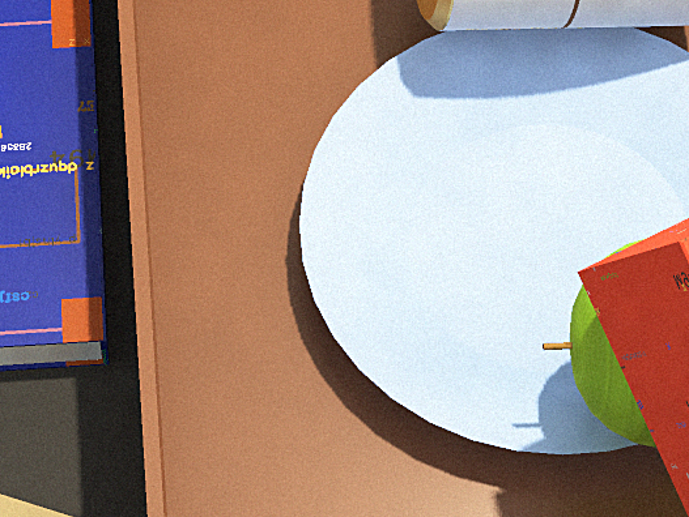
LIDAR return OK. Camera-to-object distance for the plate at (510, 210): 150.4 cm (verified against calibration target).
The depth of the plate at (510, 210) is 150.4 cm.
